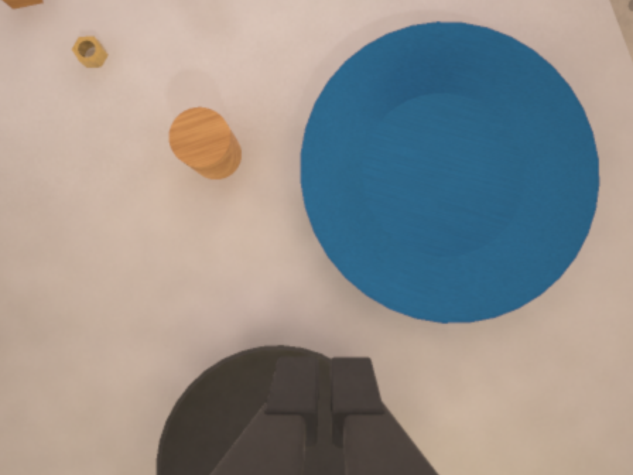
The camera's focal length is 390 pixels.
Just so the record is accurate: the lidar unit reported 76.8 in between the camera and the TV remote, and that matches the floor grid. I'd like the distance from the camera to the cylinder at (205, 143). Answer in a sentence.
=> It's about 10.1 in away.
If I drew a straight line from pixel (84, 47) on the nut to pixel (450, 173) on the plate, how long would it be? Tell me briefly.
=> approx 11.6 in
